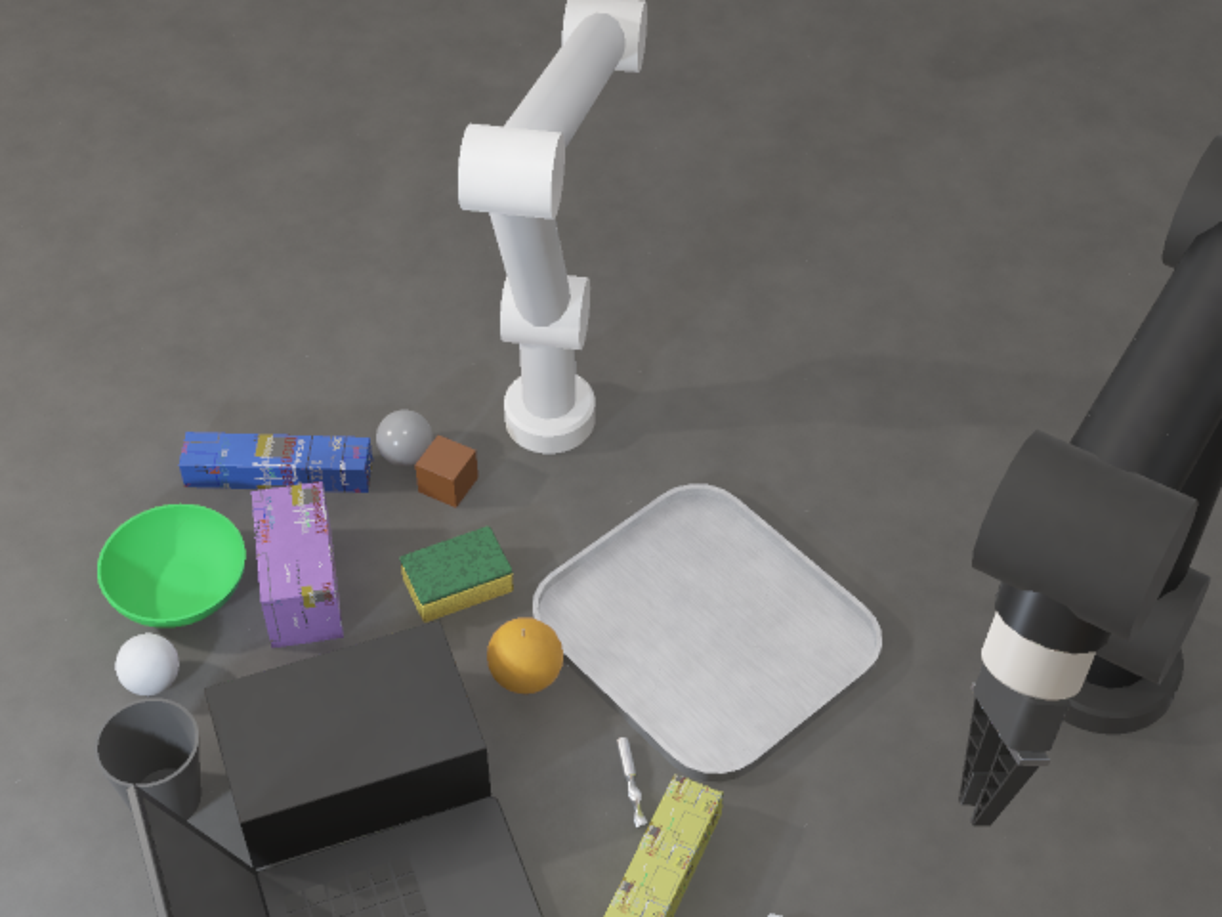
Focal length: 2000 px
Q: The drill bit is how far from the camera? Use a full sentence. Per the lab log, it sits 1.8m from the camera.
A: The camera is separated from the drill bit by 1.8m.
